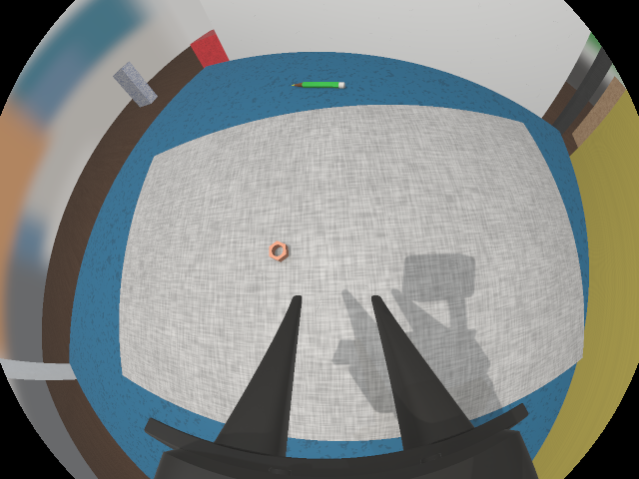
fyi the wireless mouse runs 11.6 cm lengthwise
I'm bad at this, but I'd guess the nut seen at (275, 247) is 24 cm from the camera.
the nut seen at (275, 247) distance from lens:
19.5 cm
